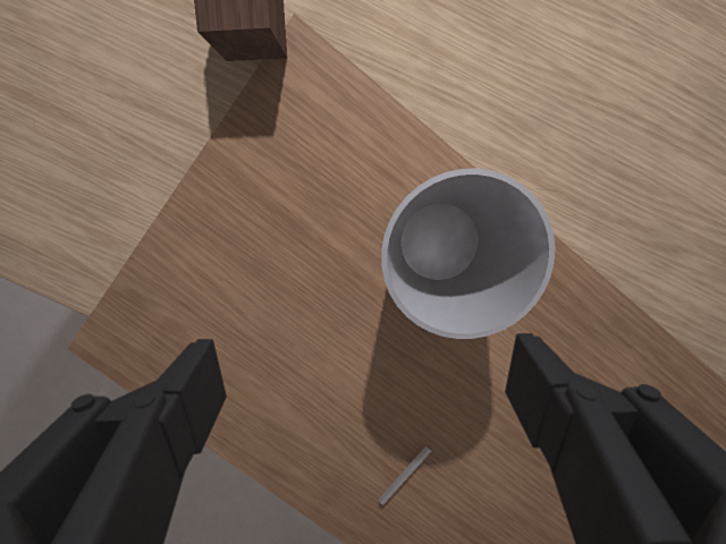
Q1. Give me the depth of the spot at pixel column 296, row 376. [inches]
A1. 11.7

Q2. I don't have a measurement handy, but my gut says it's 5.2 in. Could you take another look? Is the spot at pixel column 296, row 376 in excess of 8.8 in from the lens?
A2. yes

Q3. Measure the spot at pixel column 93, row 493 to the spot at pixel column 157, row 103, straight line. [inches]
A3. 10.9

